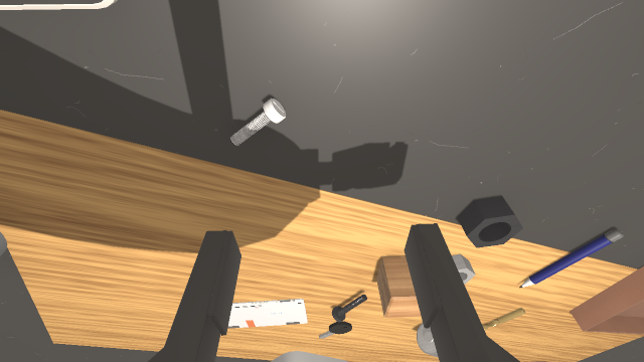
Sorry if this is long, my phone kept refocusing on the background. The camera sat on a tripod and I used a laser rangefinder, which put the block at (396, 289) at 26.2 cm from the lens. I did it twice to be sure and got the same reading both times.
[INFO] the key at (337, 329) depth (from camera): 38.7 cm
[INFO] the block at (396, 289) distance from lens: 26.2 cm
